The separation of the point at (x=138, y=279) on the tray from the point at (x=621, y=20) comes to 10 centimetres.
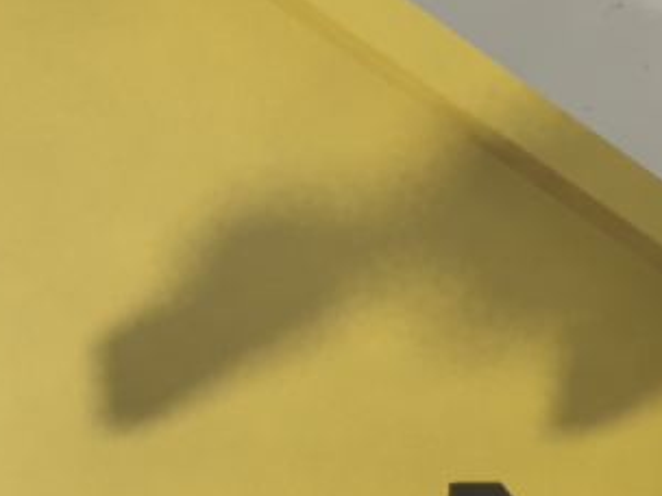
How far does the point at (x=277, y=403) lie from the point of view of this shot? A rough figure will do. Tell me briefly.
The point at (x=277, y=403) is at a depth of 15 centimetres.
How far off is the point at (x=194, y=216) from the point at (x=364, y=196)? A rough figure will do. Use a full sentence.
Measured point to point, the point at (x=364, y=196) and the point at (x=194, y=216) are 3 centimetres apart.
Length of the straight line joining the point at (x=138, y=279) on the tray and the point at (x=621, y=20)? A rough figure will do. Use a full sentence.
A string stretched from the point at (x=138, y=279) on the tray to the point at (x=621, y=20) would measure 10 centimetres.
